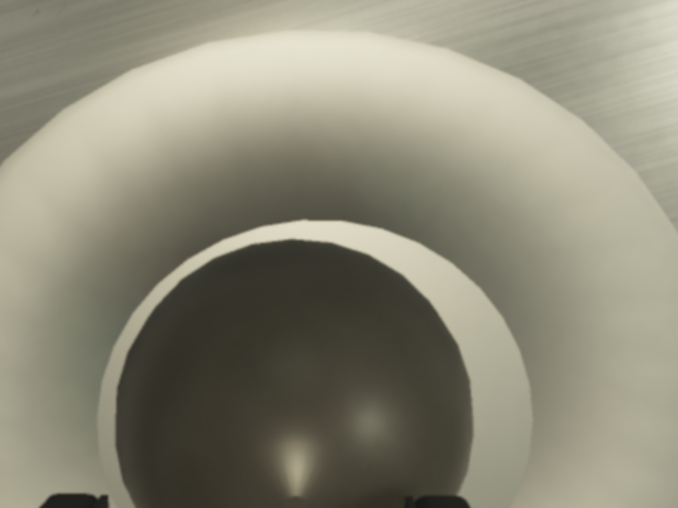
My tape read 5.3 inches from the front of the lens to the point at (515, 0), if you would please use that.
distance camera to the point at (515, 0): 5.3 inches.
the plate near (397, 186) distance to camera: 5.2 inches.
